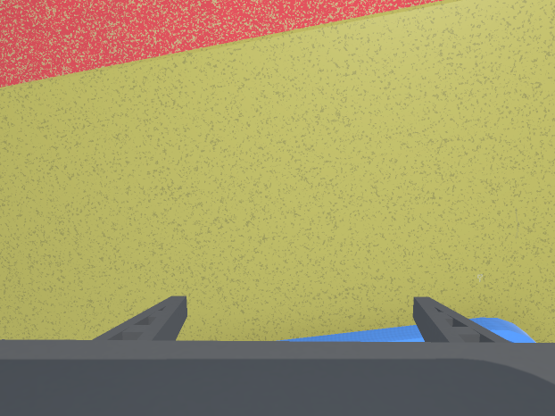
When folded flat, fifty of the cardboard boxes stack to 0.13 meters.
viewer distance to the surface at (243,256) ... 0.196 meters.
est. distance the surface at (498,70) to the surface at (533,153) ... 0.04 meters.
